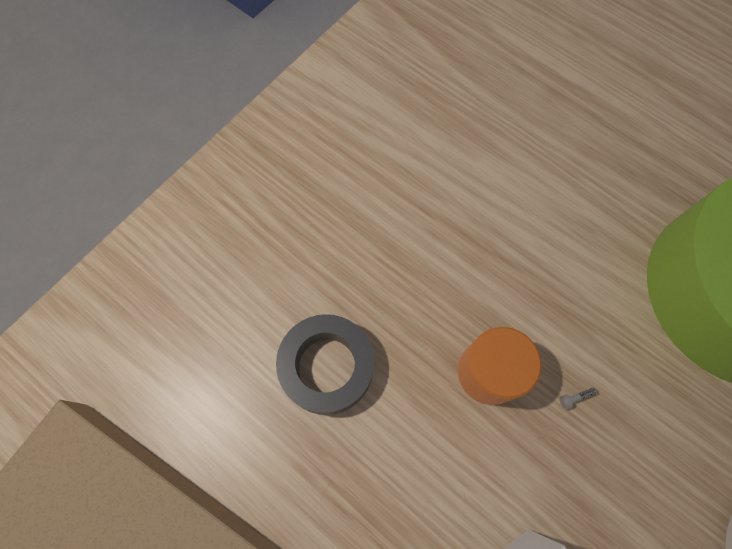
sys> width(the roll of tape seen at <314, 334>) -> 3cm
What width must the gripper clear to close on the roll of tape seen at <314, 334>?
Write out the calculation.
True size = 3.0 cm (from the question)
So the width is 3.0 cm.
